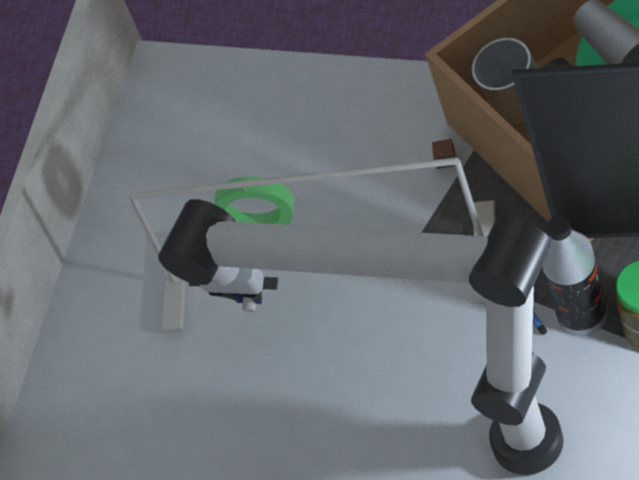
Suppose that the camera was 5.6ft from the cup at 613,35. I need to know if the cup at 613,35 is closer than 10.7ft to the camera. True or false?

True.

